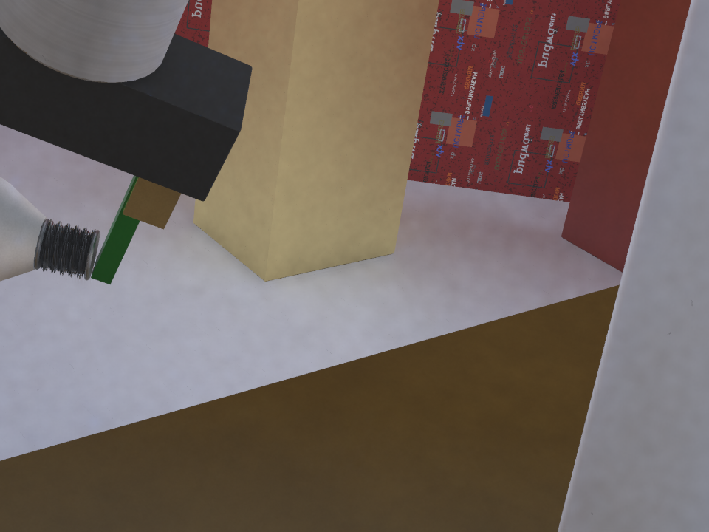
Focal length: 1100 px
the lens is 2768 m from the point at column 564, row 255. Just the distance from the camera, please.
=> It looks closer to 2768 millimeters, so I'd double-check that 2768 m.
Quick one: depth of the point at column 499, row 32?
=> around 2878 millimeters
